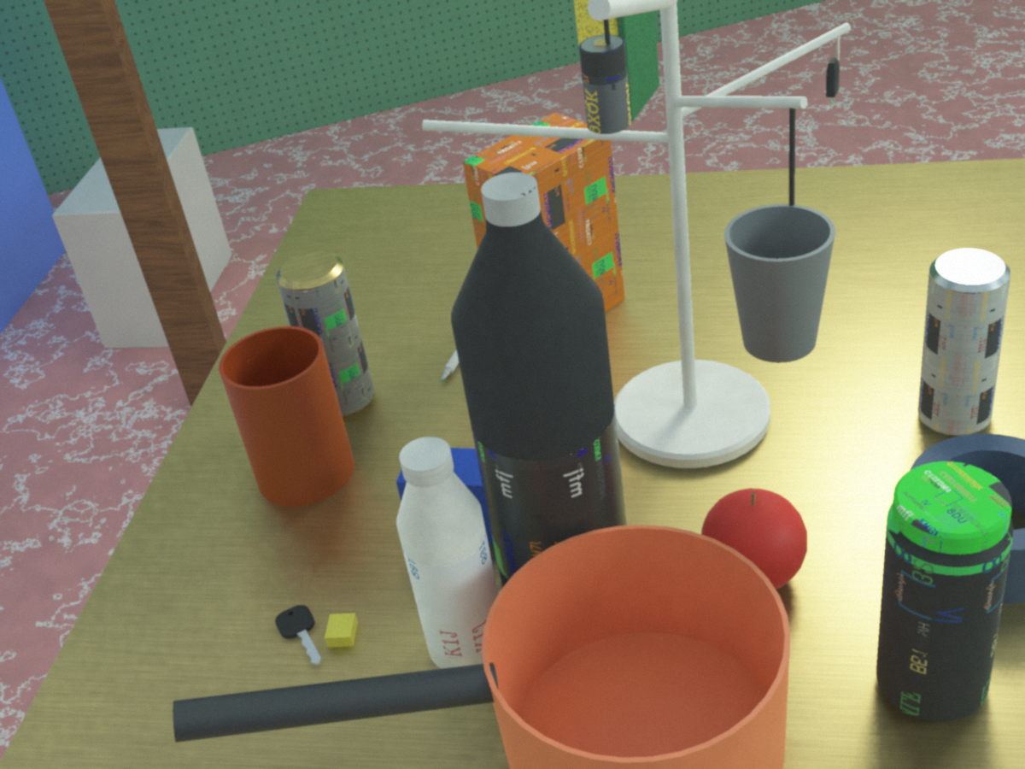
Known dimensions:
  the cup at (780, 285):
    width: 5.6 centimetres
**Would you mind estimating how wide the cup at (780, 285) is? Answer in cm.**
5.6 centimetres

